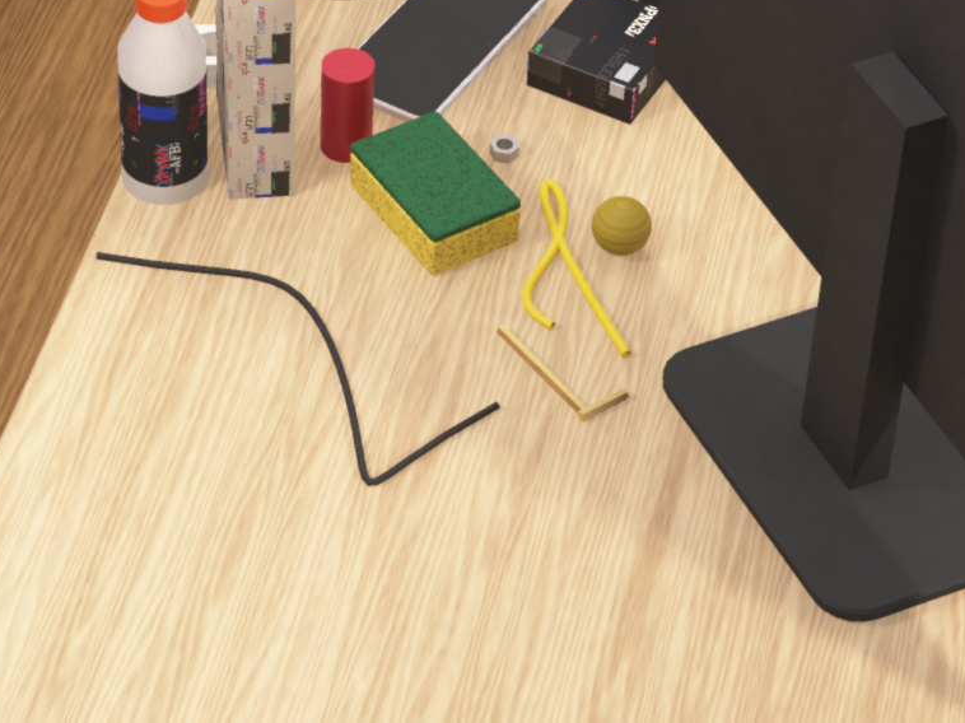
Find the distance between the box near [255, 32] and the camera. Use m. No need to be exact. ~2.2 metres.
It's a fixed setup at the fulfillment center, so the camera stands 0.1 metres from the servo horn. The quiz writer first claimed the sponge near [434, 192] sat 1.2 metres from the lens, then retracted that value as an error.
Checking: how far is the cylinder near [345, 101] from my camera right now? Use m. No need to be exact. ~2.2 metres.
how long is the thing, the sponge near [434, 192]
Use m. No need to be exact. ~0.1 metres.
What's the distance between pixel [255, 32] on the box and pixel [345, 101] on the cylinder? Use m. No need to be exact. ~0.1 metres.
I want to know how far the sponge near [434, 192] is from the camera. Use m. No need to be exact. ~2.2 metres.
